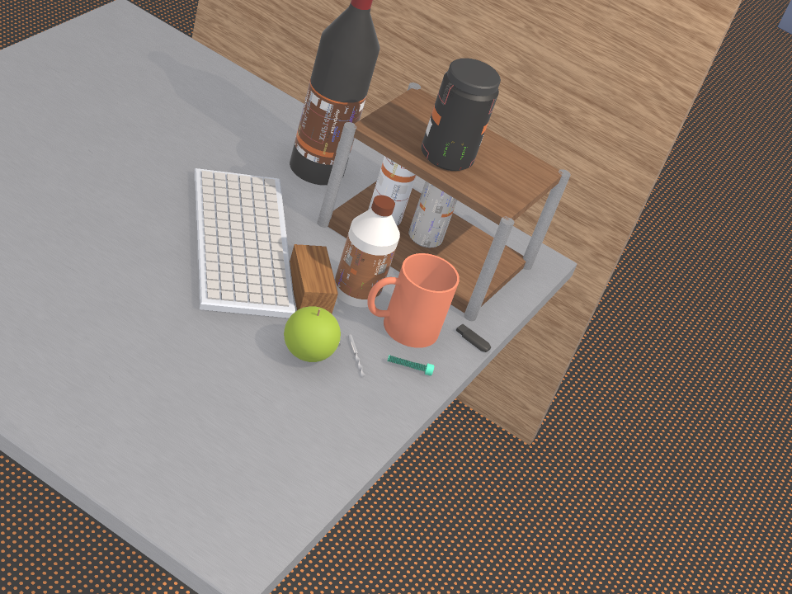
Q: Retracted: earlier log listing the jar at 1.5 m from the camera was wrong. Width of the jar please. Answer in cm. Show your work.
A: Distance ≈ 182.3 cm
Endpoints: (434, 105), (487, 123)
Apparent span = √((487 - 434)² + (123 - 105)²) = 56 px
Focal length ≈ 1340 px
Actual span = distance × apparent span / focal length = 182.3 × 56 / 1340 = 7.6 cm
